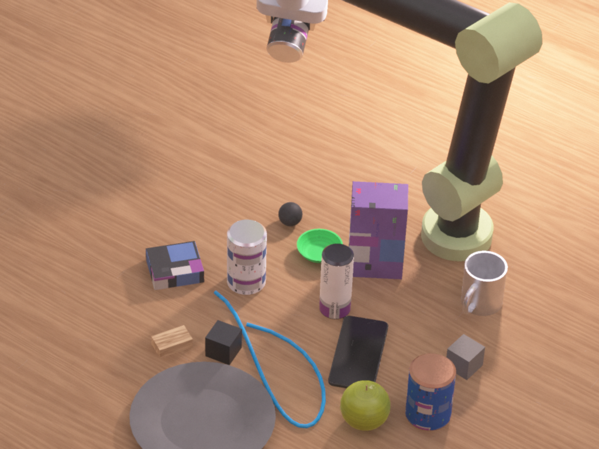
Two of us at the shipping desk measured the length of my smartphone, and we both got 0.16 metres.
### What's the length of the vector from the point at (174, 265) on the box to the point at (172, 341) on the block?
0.17 metres

